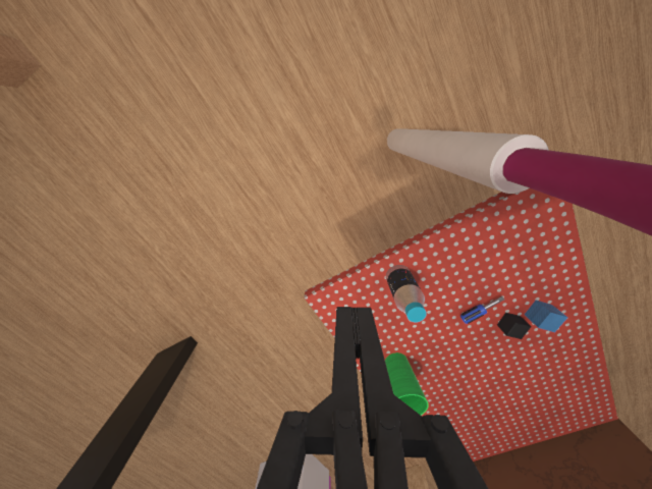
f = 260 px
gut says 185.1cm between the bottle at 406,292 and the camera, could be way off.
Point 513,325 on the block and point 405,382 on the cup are 24.5cm apart.
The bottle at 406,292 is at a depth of 43.3cm.
